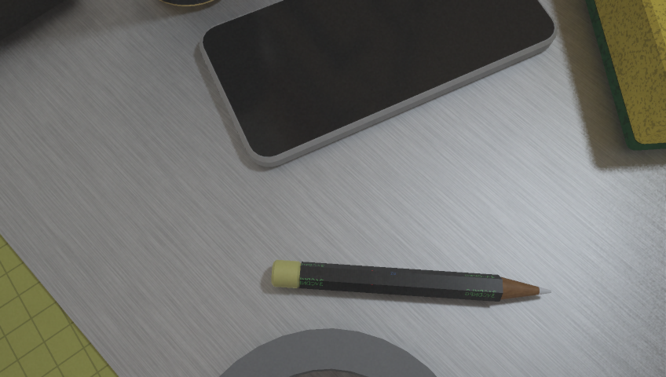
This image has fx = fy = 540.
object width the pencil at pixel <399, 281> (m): 0.01
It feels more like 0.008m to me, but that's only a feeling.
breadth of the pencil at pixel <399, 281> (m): 0.01
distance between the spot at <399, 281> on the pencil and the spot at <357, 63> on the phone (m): 0.101
